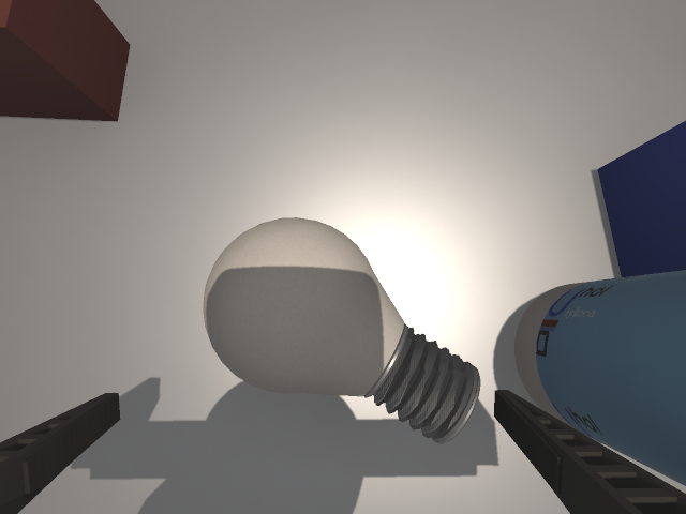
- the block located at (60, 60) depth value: 11.5 cm
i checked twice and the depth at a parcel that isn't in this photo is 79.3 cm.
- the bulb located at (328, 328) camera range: 8.4 cm
